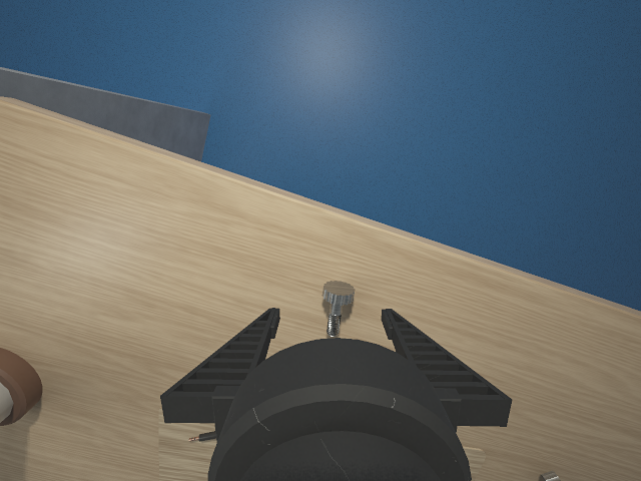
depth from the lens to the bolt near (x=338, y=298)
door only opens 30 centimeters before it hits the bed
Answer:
about 26 centimeters
